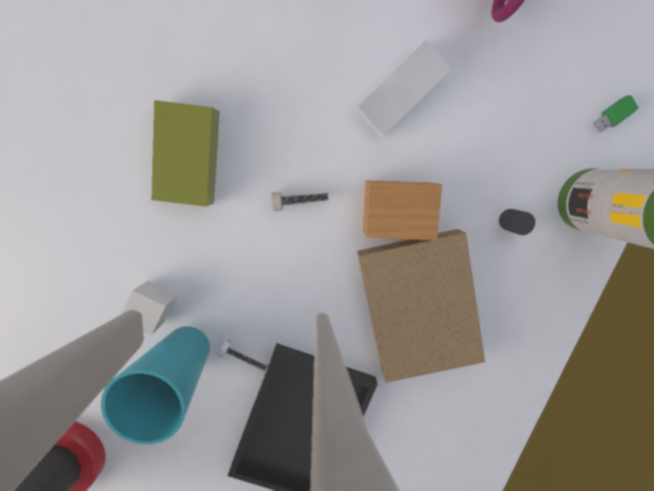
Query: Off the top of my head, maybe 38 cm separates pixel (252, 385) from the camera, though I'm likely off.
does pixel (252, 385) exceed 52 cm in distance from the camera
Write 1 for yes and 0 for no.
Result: 0
